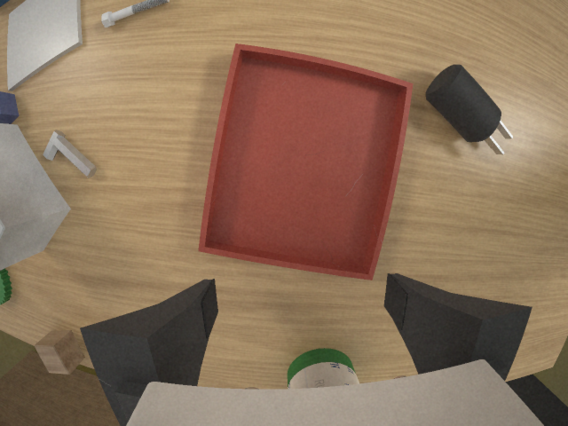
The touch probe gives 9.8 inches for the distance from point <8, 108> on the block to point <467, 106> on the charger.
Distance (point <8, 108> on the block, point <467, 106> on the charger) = 9.8 inches.
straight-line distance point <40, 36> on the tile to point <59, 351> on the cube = 7.6 inches.
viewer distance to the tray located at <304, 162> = 5.2 inches.
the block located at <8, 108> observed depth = 4.5 inches.
